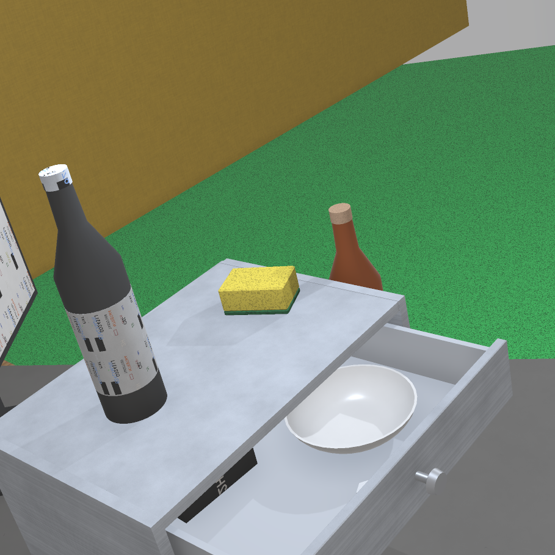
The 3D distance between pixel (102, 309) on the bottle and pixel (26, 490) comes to 25.7 cm.
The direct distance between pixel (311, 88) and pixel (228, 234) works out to 143.3 cm.
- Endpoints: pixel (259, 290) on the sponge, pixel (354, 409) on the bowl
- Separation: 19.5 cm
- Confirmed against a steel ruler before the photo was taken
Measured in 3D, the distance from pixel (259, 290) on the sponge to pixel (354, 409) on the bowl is 19.5 cm.
